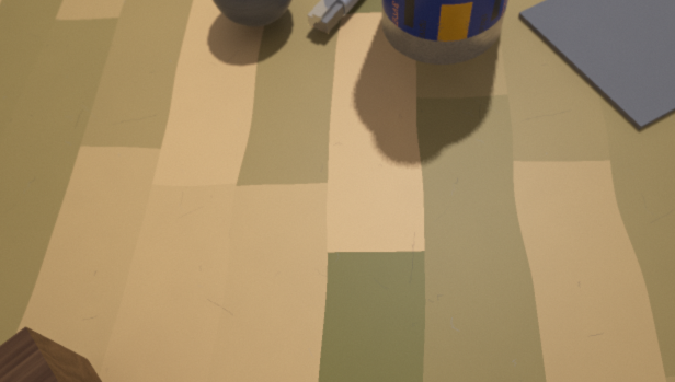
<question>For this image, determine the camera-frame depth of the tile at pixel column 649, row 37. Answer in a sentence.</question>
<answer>The camera sees the tile at pixel column 649, row 37 at a depth of 0.261 metres.</answer>
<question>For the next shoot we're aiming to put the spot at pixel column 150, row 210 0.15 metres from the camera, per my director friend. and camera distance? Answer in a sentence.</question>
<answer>Relative to the camera, the spot at pixel column 150, row 210 sits at a depth of 0.237 metres.</answer>
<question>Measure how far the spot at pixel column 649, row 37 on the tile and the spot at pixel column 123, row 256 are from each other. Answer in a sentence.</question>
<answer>The distance from the spot at pixel column 649, row 37 on the tile to the spot at pixel column 123, row 256 is 0.252 metres.</answer>
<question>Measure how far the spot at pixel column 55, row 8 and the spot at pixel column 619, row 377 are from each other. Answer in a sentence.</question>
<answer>Measured point to point, the spot at pixel column 55, row 8 and the spot at pixel column 619, row 377 are 0.322 metres apart.</answer>
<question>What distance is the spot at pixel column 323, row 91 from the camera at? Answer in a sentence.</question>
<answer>Along the camera's viewing axis, the spot at pixel column 323, row 91 is 0.263 metres out.</answer>
